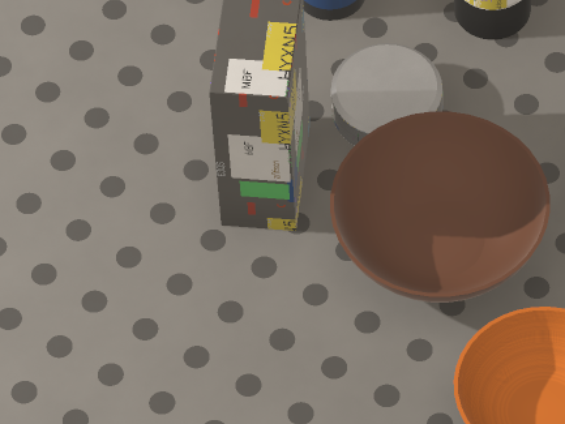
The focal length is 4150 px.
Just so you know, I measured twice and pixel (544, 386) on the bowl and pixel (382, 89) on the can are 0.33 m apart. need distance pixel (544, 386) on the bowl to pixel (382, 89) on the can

0.33 m

